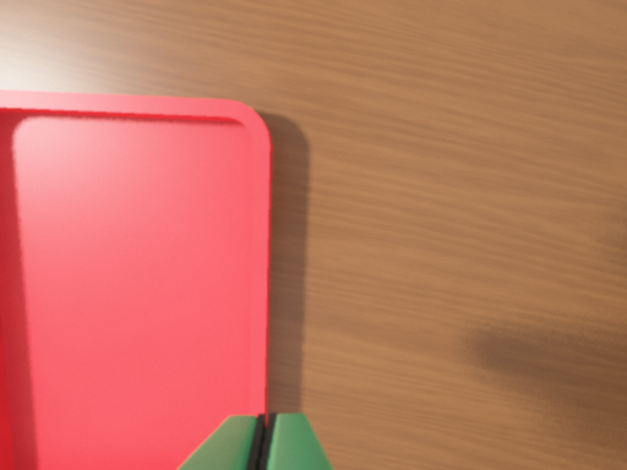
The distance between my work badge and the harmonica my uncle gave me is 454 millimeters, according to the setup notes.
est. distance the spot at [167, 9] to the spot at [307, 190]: 93 millimeters
